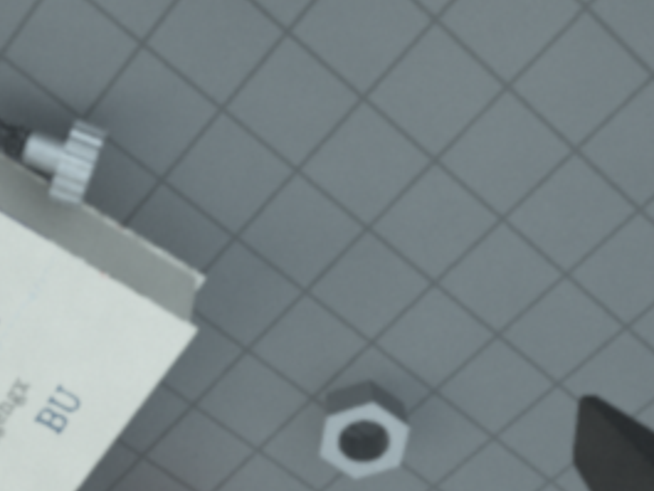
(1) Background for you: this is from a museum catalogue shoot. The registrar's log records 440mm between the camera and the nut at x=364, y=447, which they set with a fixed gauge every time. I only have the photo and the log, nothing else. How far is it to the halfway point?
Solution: 220mm
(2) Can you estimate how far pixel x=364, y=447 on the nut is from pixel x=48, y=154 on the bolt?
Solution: 190mm
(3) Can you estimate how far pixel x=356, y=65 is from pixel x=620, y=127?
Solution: 104mm
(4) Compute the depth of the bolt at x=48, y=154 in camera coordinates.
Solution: 361mm
